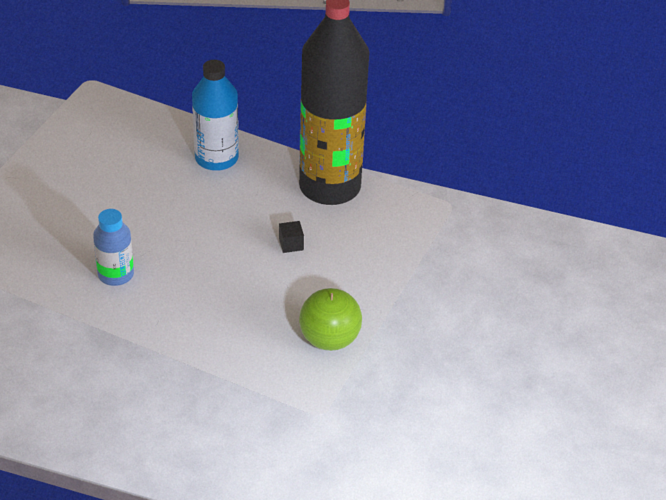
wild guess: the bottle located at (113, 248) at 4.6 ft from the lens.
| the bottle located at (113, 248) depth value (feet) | 6.2 |
